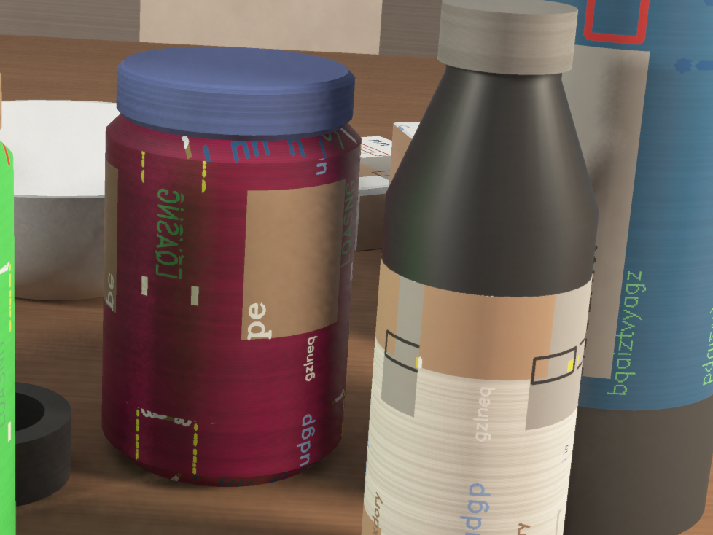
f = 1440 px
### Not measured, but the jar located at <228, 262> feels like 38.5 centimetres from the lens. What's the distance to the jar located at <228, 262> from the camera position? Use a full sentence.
The range from the camera to the jar located at <228, 262> is 39 centimetres.

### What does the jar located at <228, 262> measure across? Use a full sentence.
The physical width of the jar located at <228, 262> comes out to 7.2 centimetres.

